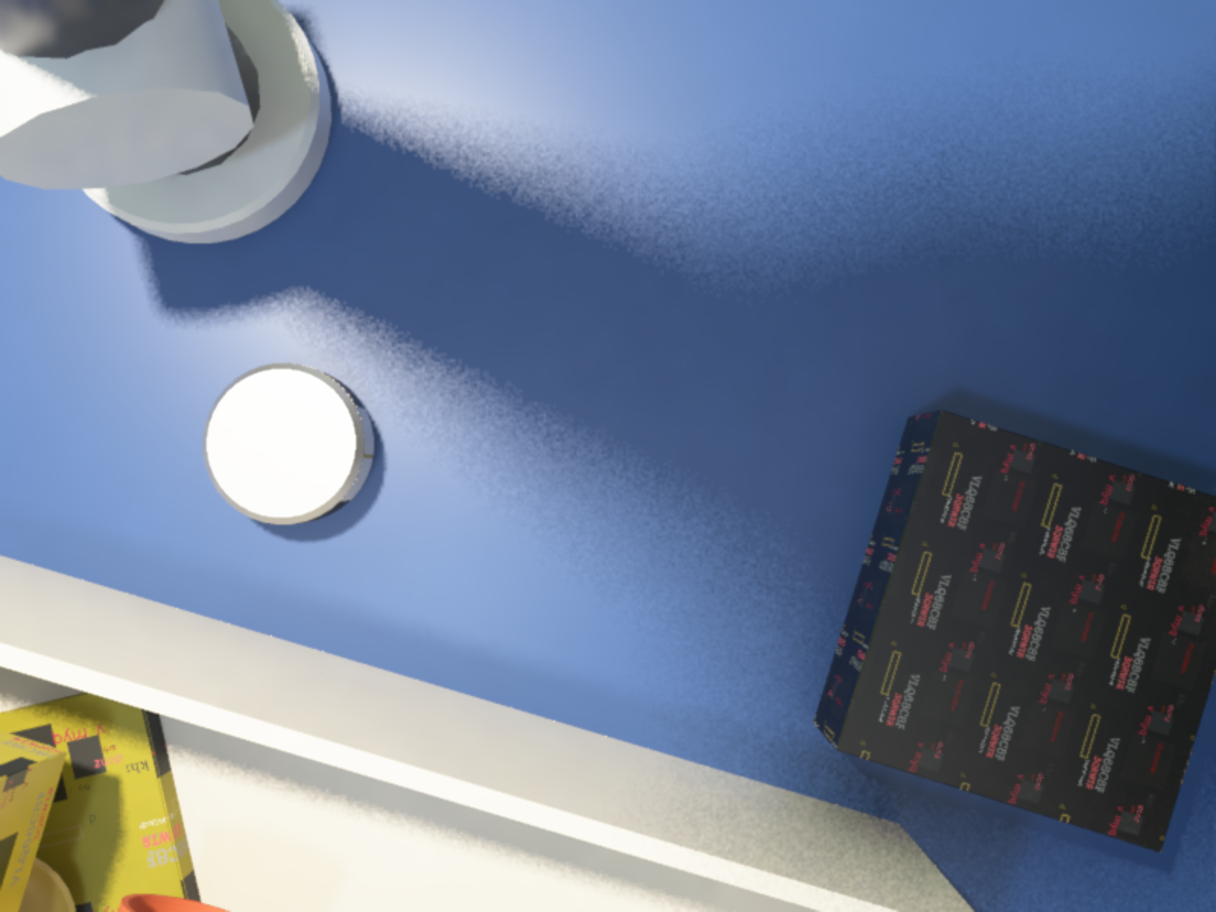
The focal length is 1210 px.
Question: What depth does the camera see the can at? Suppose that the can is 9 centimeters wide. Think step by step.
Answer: True size = 9.0 cm (given)
Endpoints: (202, 443), (373, 443)
Size in the image = 373 - 202 = 171 px
Distance from the camera = focal length × true size / size in the image = 1210 × 9.0 / 171 = 63.7 cm
